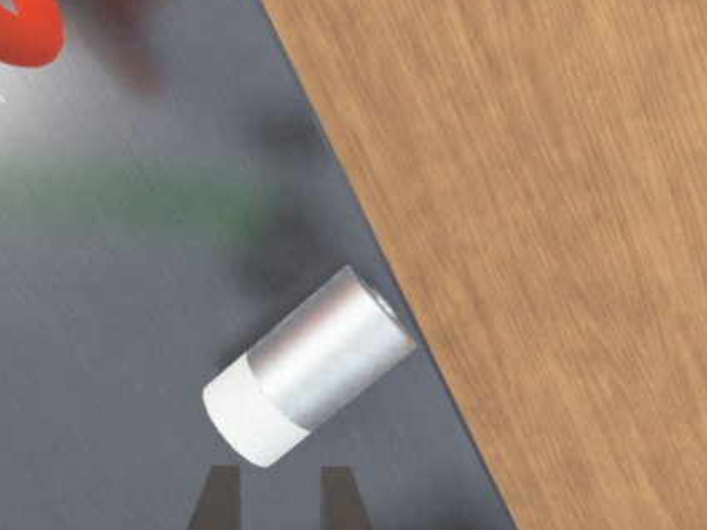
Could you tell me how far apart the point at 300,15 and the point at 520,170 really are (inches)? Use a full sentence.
In the real scene, the point at 300,15 and the point at 520,170 are separated by 14 inches, point to point.

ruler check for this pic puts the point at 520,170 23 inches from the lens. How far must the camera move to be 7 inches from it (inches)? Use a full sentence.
That comes to 16 inches.

